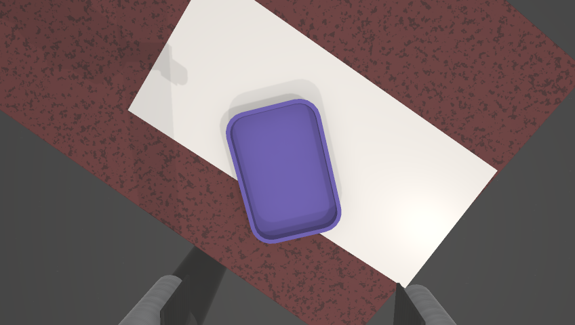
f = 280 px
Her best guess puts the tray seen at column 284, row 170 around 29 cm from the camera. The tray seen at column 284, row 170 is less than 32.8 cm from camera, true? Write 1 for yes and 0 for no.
0
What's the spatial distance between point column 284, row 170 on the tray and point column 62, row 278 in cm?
119.2
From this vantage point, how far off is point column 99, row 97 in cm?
38.5
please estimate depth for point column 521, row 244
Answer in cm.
105.5
